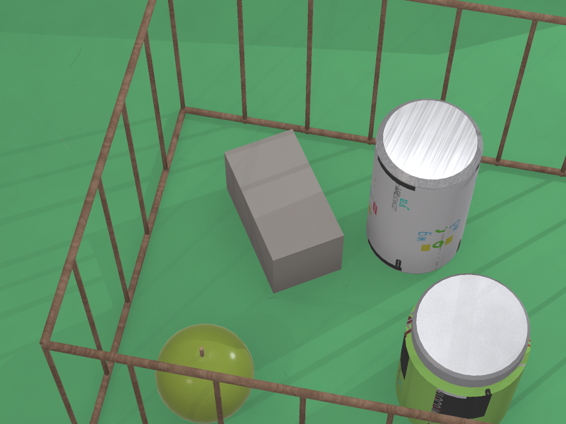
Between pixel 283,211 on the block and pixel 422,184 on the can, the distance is 0.112 m.
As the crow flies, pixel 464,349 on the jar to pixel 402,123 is 0.148 m.
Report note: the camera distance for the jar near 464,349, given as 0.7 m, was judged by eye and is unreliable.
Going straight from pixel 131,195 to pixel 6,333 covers 0.131 m.
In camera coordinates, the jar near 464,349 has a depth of 0.762 m.
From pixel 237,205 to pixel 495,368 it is 0.241 m.
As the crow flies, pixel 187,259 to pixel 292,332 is 0.09 m.
